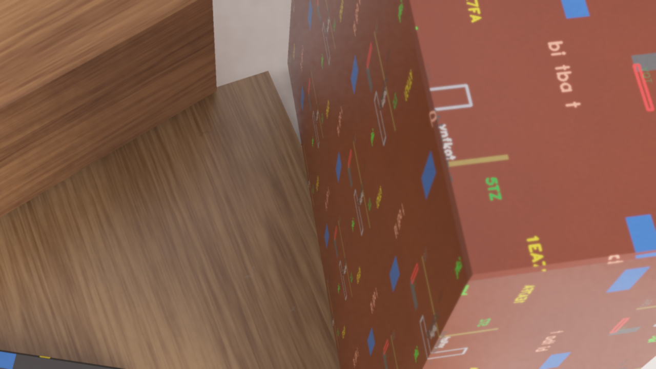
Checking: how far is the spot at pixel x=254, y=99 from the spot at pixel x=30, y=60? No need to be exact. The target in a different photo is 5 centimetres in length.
around 10 centimetres
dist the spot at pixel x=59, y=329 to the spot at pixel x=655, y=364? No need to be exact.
around 21 centimetres
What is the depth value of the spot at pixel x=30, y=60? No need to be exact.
around 36 centimetres
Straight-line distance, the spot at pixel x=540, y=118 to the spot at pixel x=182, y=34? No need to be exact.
around 20 centimetres
